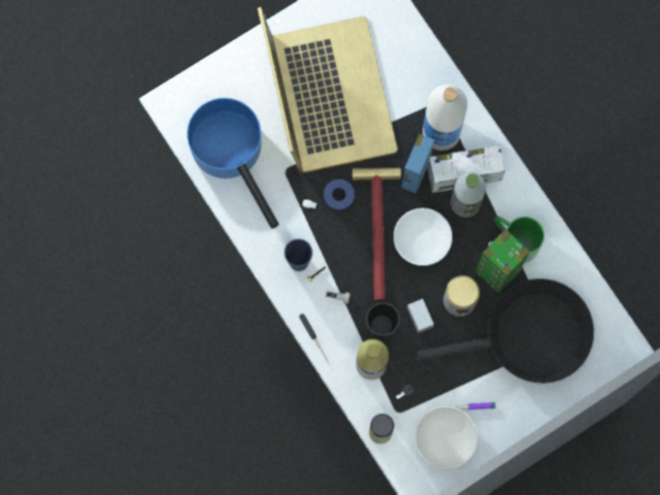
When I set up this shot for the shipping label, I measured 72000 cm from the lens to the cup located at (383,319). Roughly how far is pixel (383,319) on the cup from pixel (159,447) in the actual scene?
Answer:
90 cm.
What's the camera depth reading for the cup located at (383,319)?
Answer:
About 443 cm, going by the photo. Is 72000 cm a typo?
